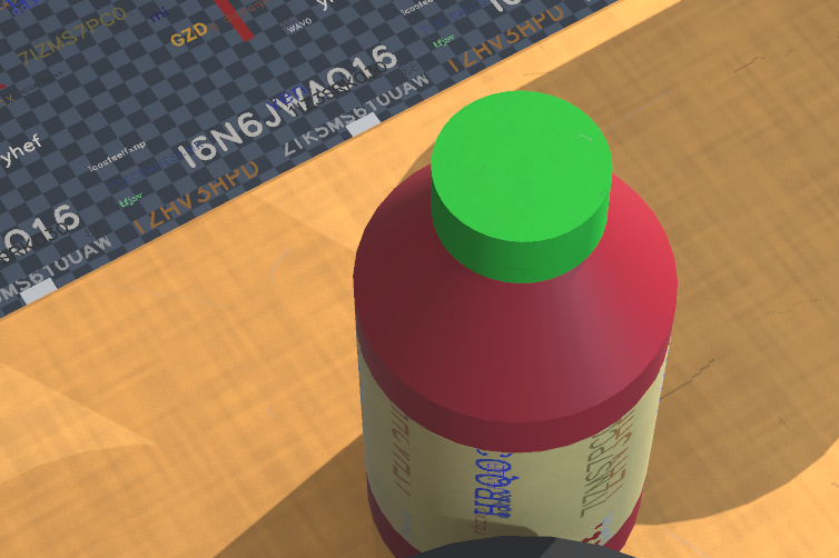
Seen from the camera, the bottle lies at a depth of 0.382 m.
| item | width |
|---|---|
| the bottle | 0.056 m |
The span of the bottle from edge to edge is 0.056 m.
